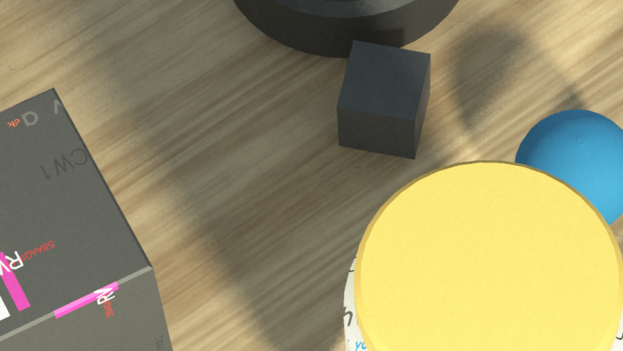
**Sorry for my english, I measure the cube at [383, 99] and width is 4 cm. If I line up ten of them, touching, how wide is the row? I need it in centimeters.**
40 cm

